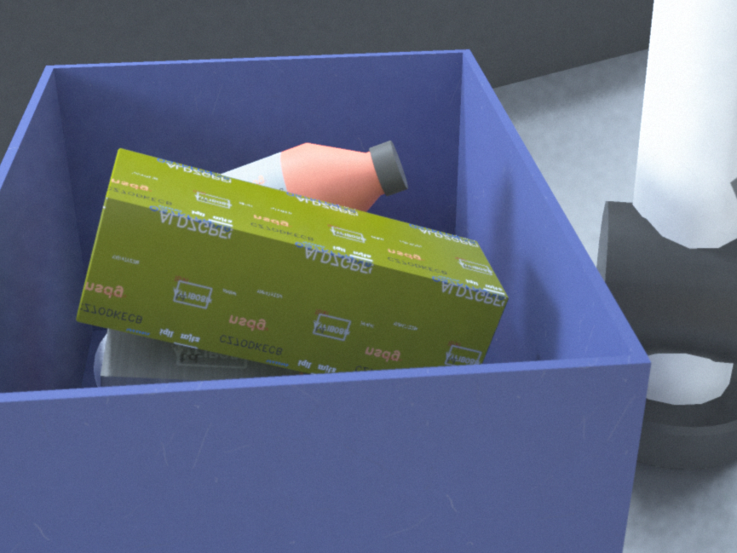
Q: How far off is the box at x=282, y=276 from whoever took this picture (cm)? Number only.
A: 52.6
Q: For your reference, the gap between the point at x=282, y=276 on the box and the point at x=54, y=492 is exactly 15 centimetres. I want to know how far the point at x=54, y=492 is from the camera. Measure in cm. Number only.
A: 45.2
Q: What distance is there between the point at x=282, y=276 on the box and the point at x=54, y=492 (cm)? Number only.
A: 15
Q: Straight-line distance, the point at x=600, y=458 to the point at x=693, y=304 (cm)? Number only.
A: 24.6
